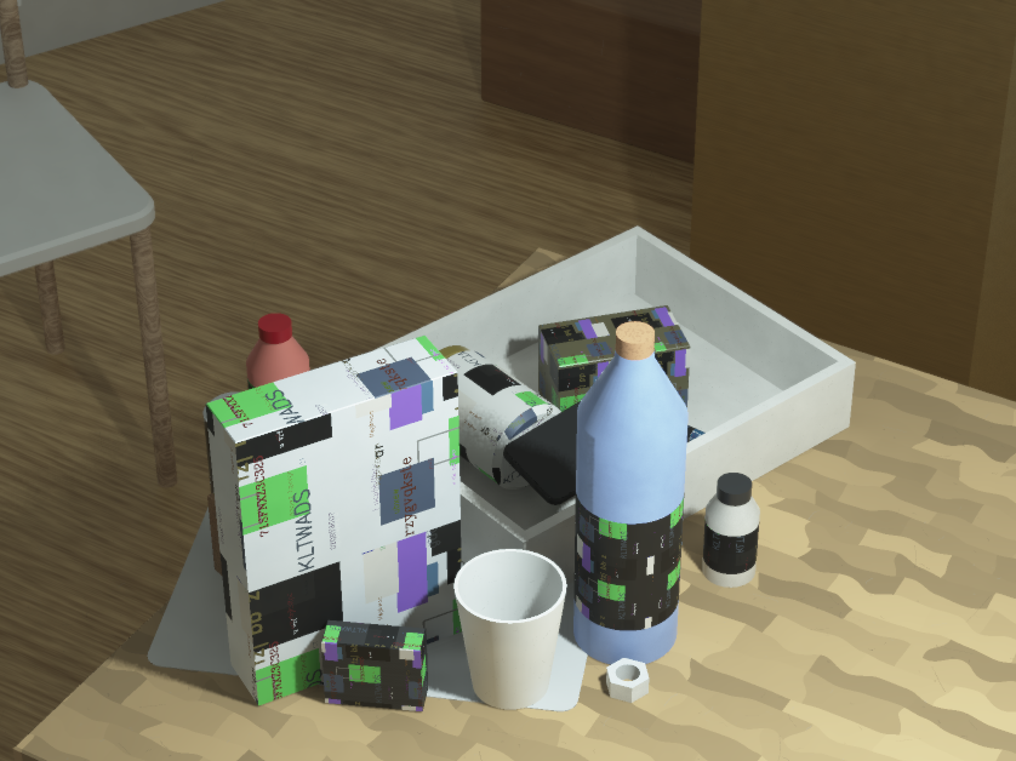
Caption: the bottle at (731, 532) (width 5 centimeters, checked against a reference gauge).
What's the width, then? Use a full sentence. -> The span of the bottle at (731, 532) from edge to edge is 5 centimeters.
